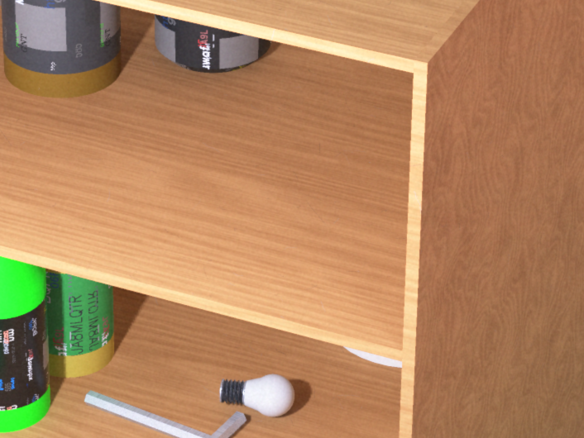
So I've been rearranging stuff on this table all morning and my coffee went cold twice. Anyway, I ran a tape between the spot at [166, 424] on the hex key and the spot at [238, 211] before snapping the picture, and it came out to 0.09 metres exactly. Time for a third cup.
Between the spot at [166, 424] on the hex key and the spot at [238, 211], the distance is 0.09 metres.
